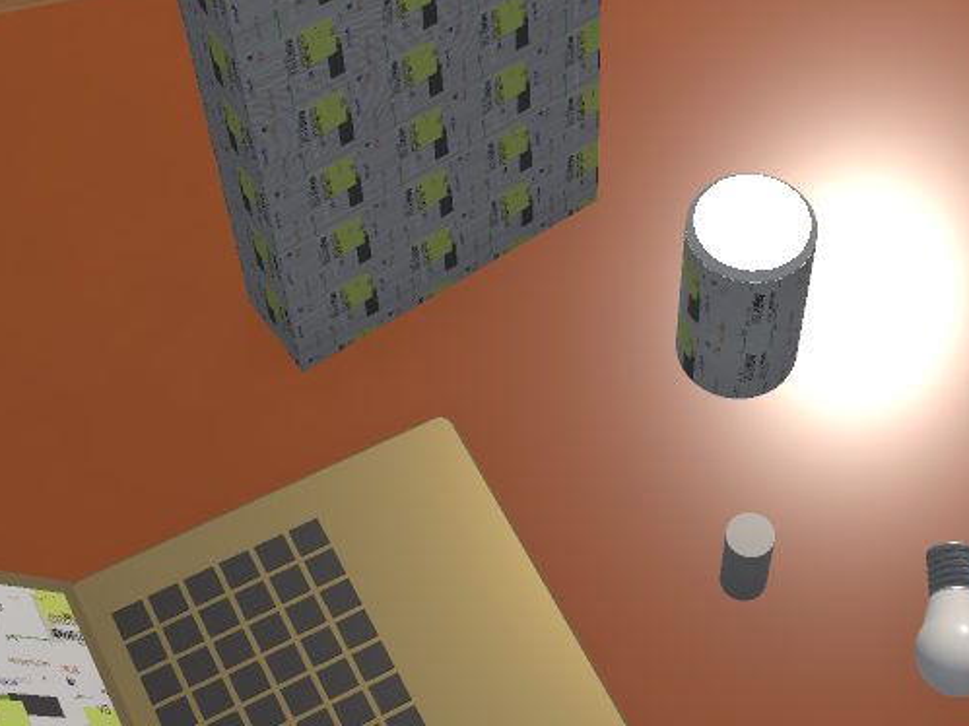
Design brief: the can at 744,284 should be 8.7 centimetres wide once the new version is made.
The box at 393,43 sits 95.7 centimetres from the camera.
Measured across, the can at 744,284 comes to 6.2 centimetres.
